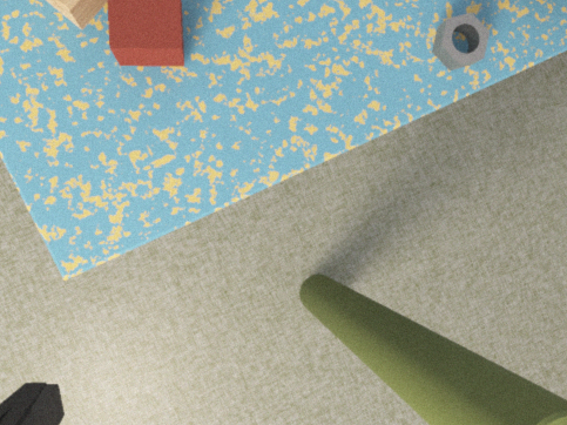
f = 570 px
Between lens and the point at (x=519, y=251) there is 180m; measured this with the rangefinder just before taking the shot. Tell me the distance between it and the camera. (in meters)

About 1.403m, going by the photo. Is 180m a typo?

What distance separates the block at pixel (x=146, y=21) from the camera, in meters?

Roughly 0.338m from the viewpoint.

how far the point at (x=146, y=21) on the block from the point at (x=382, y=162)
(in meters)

The distance is about 1.065m.

